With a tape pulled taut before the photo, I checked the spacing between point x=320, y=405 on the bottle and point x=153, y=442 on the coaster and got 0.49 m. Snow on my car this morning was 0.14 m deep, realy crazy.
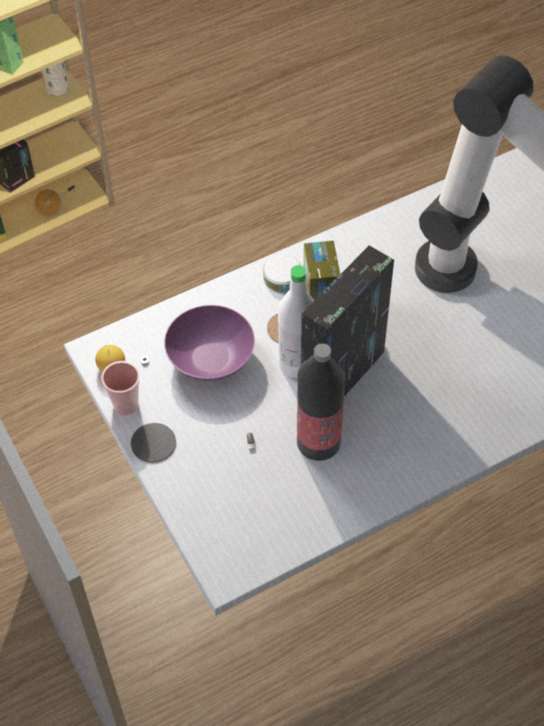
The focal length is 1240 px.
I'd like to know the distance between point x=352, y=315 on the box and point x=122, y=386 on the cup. 0.66 m.
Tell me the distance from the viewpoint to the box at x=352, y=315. 2.96 m.
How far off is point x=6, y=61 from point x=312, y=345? 1.98 m.
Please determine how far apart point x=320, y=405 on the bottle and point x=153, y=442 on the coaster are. 0.49 m.
